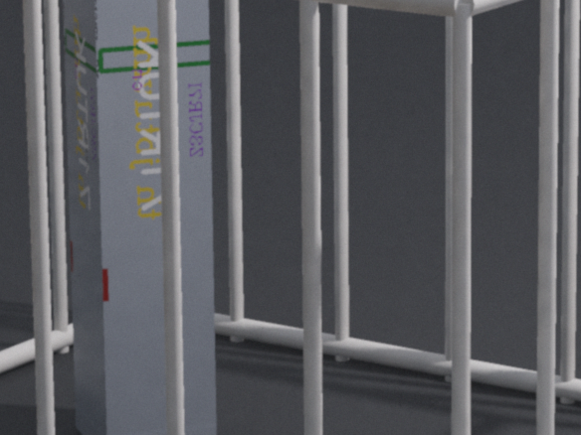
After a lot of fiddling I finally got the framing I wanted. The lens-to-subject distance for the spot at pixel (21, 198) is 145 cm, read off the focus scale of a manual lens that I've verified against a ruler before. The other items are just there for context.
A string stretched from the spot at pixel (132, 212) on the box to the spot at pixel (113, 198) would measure 1 cm.
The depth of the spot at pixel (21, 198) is 145 cm.
